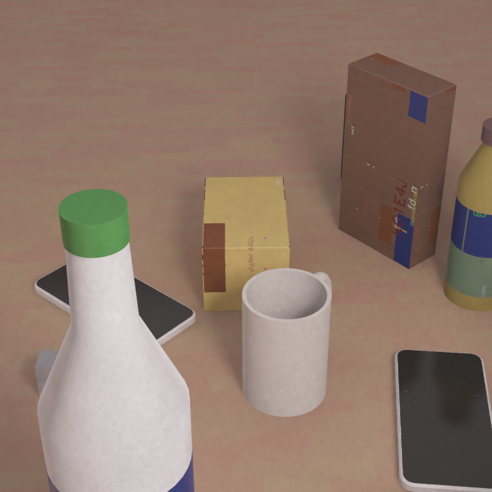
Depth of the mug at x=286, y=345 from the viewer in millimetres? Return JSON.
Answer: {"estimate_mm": 702}
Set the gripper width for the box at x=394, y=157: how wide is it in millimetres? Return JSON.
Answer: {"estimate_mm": 98}
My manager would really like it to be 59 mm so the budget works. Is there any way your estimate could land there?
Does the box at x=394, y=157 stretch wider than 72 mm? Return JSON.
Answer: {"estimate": true}
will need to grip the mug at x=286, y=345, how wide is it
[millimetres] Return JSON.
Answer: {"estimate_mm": 64}
